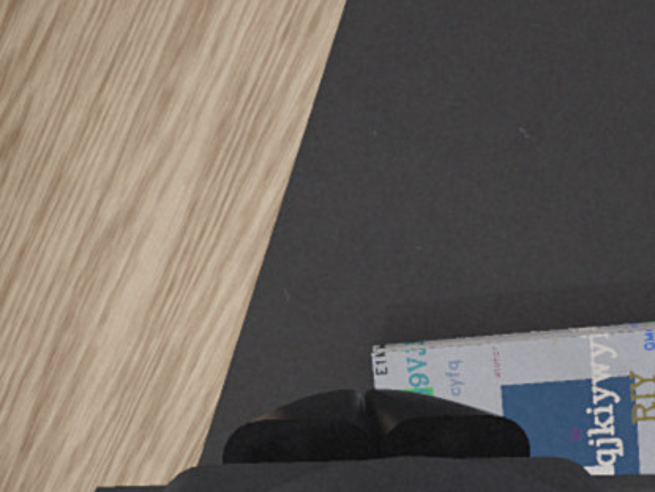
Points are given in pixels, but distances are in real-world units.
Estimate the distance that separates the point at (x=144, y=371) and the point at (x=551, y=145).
227 millimeters
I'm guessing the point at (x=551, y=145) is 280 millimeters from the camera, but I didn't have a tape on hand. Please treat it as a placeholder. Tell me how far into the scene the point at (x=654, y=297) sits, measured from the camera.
280 millimeters
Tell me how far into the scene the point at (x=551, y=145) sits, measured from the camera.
282 millimeters
